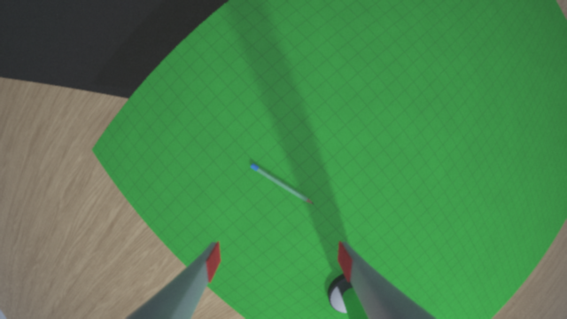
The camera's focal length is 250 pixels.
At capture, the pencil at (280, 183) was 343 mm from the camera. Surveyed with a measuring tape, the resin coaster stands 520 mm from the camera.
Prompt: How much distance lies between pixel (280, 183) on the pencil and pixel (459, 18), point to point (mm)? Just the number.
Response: 430

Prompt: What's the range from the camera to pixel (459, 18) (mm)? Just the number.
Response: 316

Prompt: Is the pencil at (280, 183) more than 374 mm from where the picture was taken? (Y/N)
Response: N

